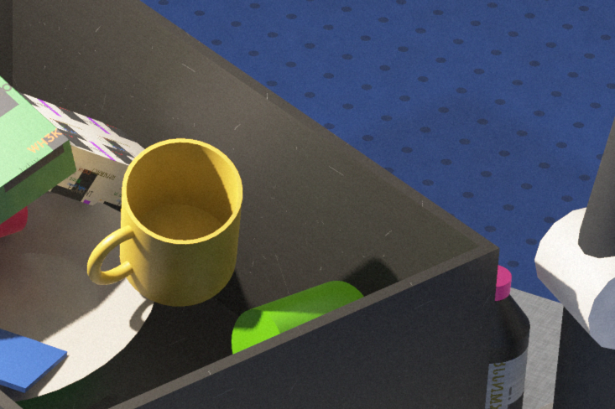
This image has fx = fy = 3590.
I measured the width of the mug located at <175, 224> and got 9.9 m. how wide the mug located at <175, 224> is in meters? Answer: I think there's been a mix-up: it looks like 0.09 m, not 9.9 m.
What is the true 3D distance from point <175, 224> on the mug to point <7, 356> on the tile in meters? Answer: Estimated: 0.17 m.
